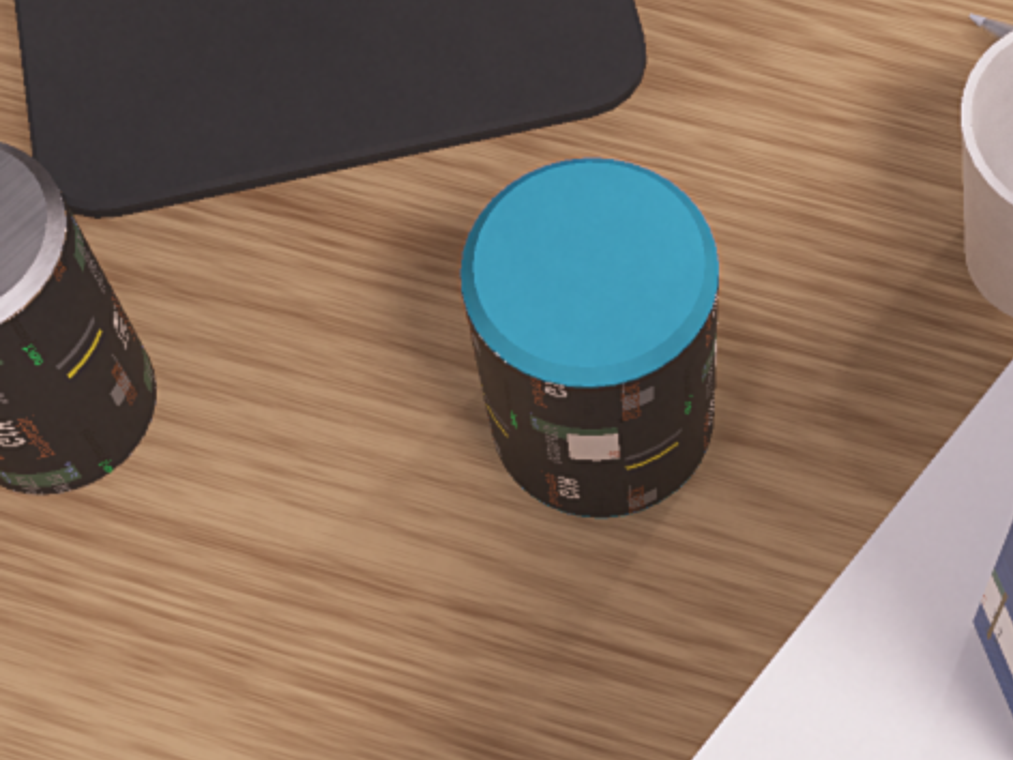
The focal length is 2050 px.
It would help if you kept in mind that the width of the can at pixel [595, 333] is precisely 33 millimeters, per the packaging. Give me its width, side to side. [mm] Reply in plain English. 33 millimeters
